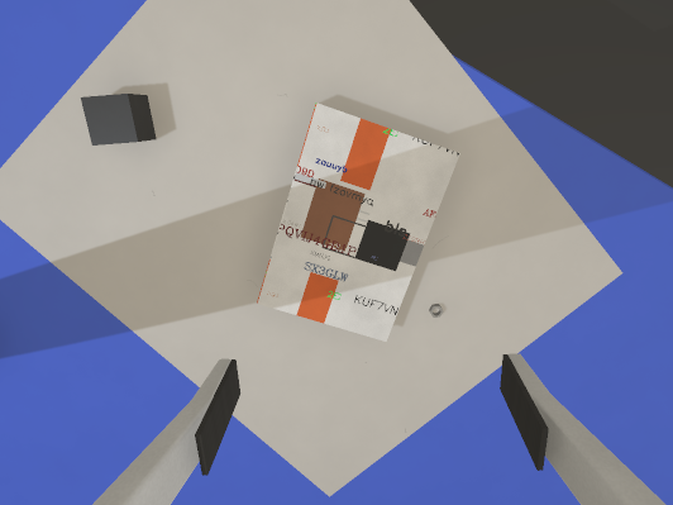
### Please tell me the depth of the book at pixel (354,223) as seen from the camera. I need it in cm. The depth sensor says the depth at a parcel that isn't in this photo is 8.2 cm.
43.7

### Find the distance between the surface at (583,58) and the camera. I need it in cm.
103.6

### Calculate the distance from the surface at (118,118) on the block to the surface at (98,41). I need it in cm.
8.3

